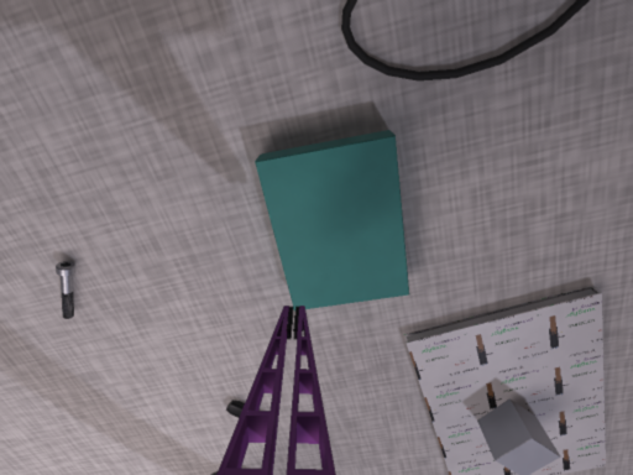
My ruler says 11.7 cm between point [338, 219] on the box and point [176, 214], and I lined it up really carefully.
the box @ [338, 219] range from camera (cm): 22.2
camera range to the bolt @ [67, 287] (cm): 26.5
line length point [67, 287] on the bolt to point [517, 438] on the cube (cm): 37.4
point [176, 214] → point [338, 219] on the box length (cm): 11.7
